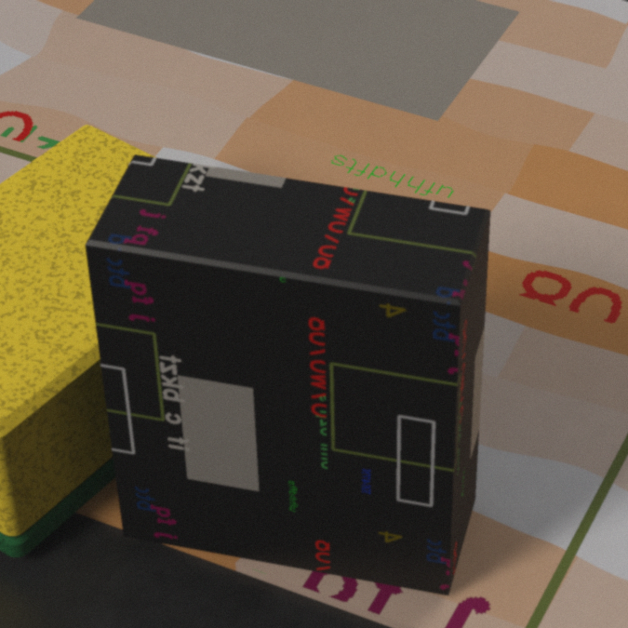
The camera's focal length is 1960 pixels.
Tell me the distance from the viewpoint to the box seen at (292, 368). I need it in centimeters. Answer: 38.6 centimeters
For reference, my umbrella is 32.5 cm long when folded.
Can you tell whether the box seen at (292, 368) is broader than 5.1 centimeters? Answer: Yes
